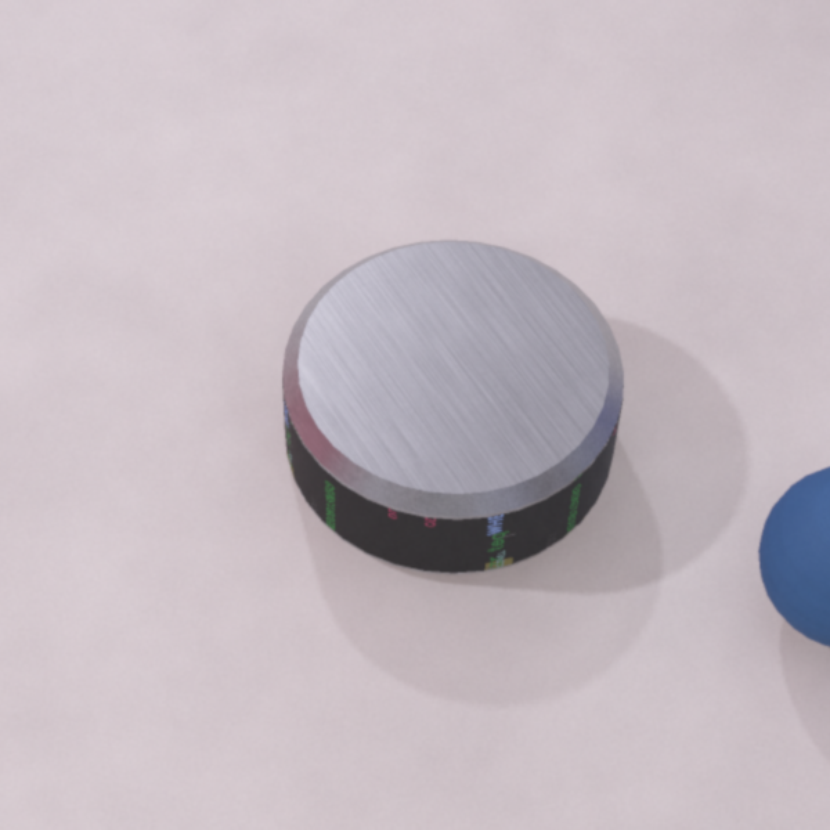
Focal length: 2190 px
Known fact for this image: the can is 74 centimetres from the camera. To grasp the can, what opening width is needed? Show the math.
Distance from the camera ≈ 74.0 cm (your figure)
Endpoints: (284, 407), (620, 407)
Apparent size = 620 - 284 = 336 px
Real size = distance from the camera · apparent size / focal length = 74.0 · 336 / 2190 = 11.4 cm
